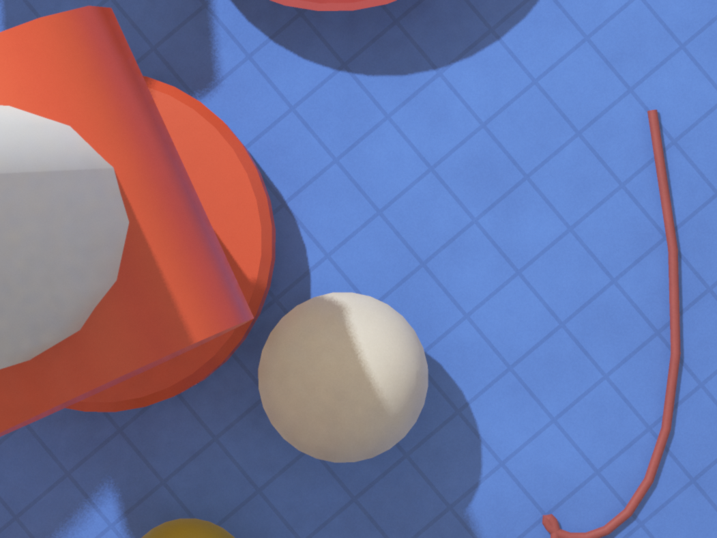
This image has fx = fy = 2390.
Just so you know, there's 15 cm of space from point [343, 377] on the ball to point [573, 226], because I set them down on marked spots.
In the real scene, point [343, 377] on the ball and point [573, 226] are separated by 15 cm, point to point.
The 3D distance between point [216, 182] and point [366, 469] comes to 16 cm.
